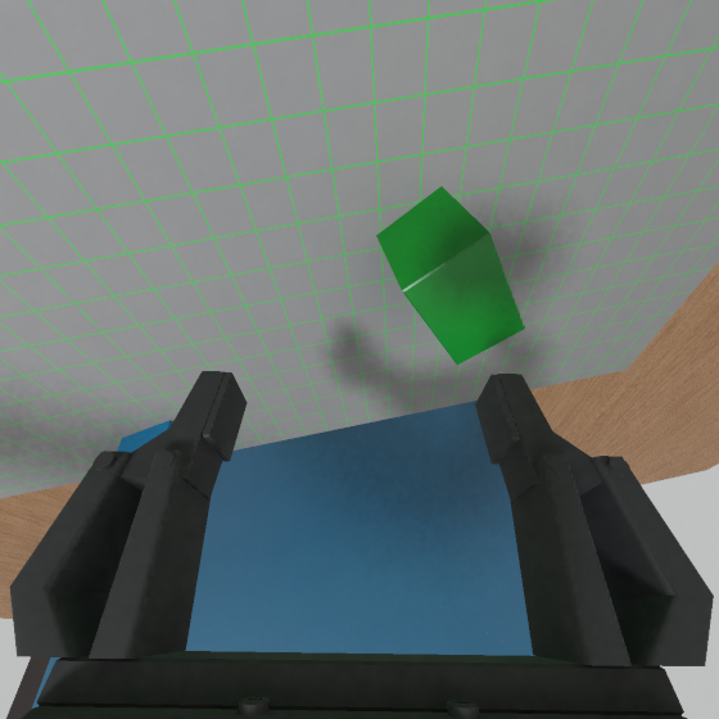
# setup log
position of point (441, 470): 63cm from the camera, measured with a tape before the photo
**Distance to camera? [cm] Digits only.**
63

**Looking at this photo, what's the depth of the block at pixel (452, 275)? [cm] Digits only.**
13.4

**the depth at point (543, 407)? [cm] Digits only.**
210.6

